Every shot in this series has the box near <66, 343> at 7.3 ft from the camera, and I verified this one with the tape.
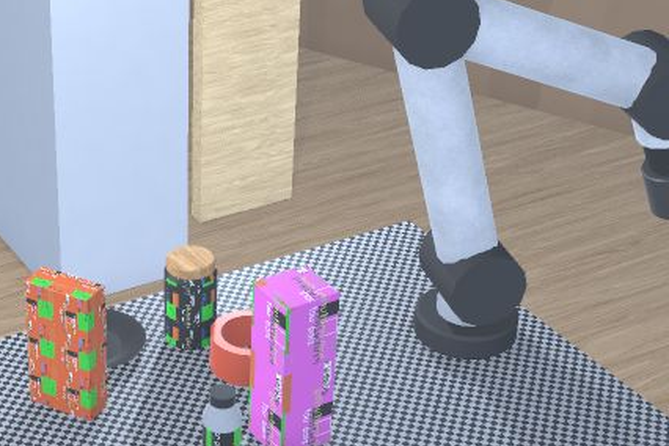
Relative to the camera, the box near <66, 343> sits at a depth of 7.3 ft.
